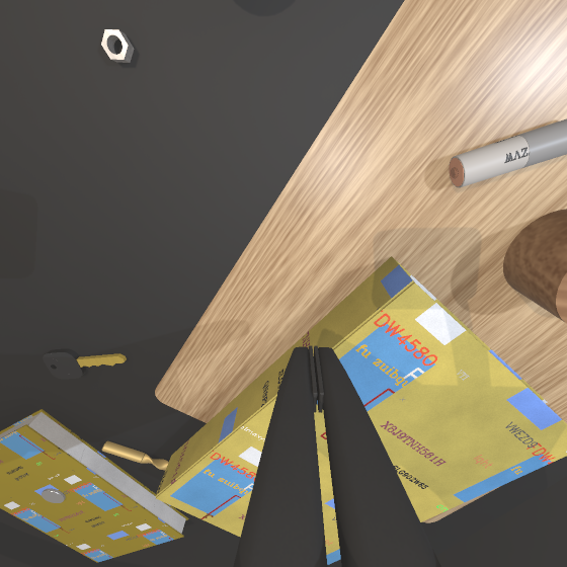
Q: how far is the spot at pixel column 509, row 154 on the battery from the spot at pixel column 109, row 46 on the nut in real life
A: Approximately 17.3 centimeters.
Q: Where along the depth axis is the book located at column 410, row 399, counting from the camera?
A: Approximately 15.7 centimeters.
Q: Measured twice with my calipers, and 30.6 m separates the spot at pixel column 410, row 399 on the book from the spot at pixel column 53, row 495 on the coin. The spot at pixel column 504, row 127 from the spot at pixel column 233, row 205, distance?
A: Approximately 13 centimeters.
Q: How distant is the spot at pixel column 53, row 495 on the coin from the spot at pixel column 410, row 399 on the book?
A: About 30.6 centimeters, going by the photo. Is 30.6 m a typo?
